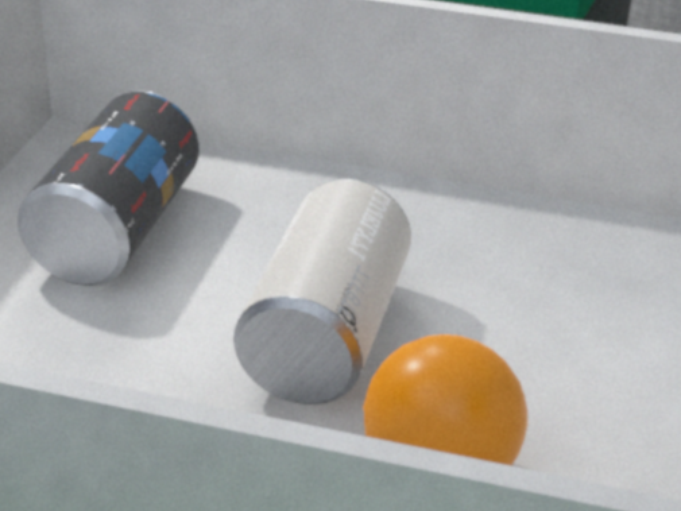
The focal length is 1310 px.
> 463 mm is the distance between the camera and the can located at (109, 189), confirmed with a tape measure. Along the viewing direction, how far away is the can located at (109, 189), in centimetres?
46.3
